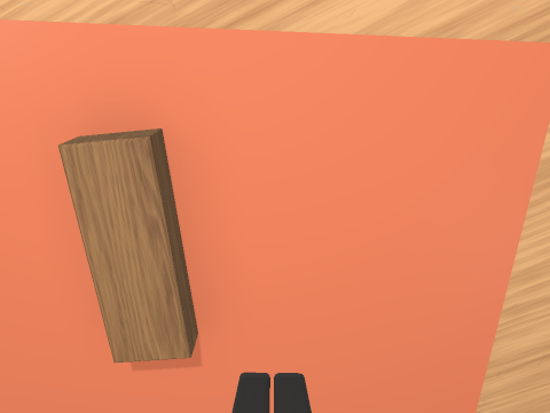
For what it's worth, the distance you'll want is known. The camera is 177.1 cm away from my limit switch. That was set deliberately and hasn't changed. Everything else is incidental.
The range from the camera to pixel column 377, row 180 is 25.2 cm.
